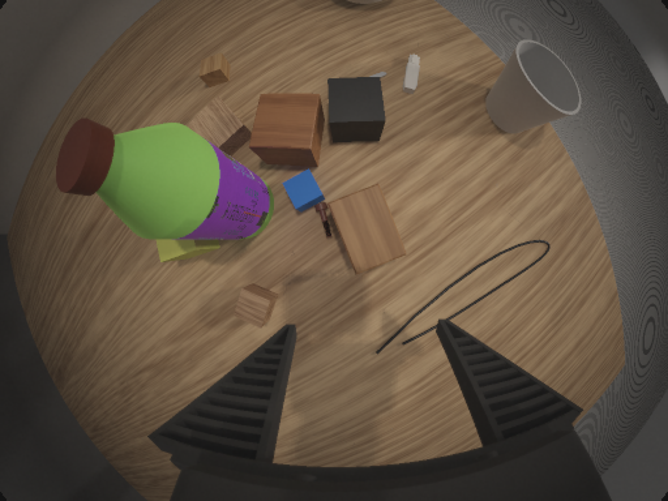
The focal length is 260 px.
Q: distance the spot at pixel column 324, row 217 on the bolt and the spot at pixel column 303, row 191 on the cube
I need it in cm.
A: roughly 3 cm
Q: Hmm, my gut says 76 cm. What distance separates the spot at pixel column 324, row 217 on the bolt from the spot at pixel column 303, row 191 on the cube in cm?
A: roughly 3 cm
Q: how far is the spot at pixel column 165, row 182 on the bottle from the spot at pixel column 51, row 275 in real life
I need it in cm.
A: roughly 50 cm
